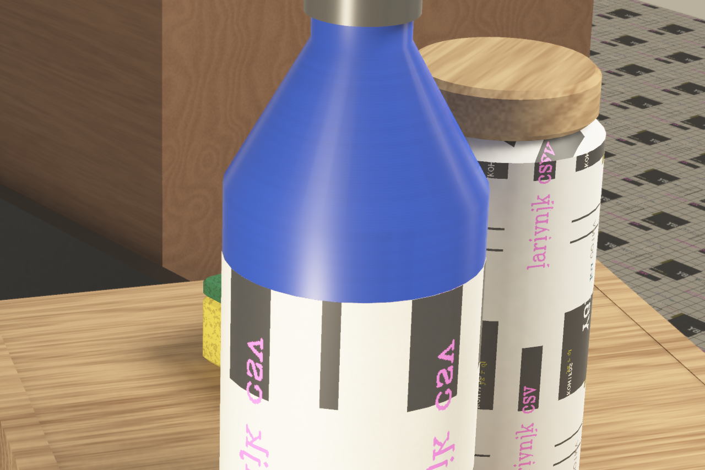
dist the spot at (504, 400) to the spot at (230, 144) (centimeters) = 113.2
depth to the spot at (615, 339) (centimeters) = 79.3
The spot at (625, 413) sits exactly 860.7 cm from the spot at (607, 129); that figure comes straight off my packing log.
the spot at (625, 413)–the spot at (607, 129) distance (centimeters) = 860.7
